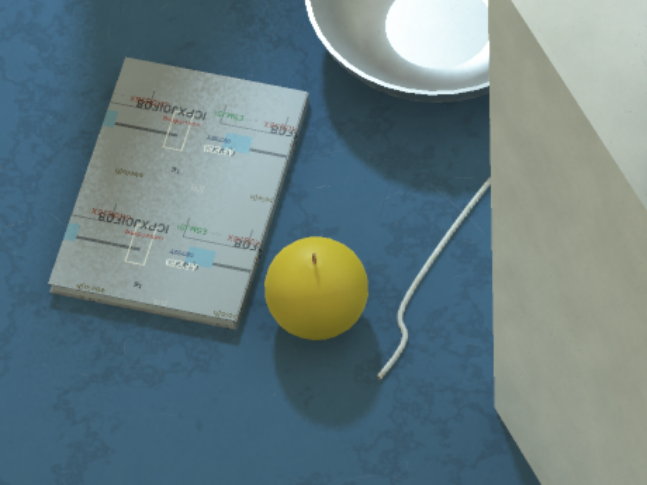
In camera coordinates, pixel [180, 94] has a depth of 3.36m.
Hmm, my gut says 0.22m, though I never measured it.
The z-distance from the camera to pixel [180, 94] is 3.36m.
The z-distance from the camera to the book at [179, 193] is 3.32m.
